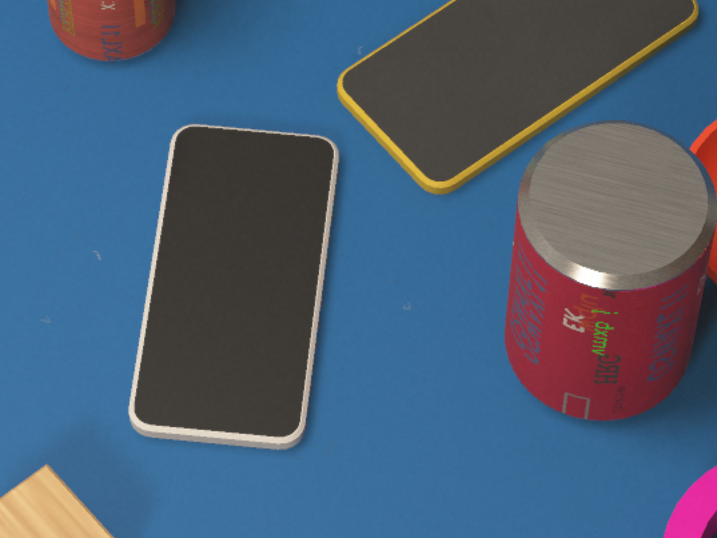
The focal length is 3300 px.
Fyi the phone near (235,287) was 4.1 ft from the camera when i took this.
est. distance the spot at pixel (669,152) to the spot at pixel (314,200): 0.5 ft.
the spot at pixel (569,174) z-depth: 3.8 ft.
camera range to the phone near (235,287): 4.1 ft.
